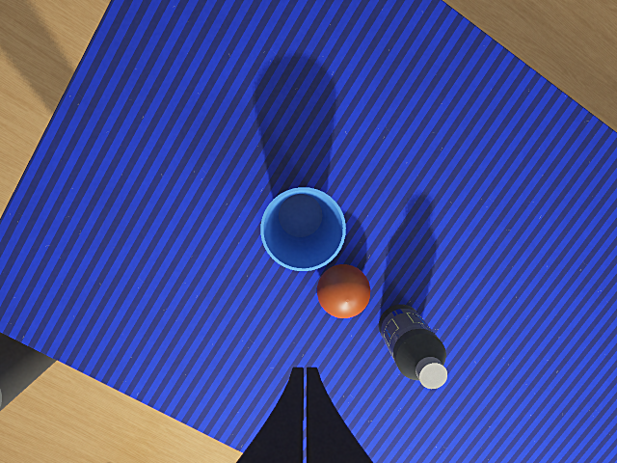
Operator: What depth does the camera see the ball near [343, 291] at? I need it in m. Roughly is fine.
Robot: 0.46
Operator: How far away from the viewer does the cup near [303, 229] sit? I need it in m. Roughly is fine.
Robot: 0.5
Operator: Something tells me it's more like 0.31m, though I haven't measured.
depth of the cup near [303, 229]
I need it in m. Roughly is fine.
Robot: 0.5
